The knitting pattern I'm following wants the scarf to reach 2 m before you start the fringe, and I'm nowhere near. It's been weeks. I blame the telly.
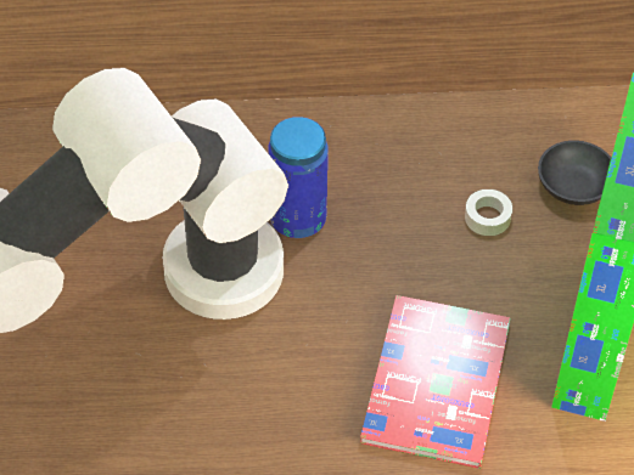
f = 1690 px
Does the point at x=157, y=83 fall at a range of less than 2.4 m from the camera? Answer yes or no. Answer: No
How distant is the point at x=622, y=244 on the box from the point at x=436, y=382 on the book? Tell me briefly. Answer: Roughly 0.3 m.
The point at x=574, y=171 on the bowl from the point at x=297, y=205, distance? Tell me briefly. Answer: 0.3 m
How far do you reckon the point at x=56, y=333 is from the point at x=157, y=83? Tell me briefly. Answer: Around 1.2 m.
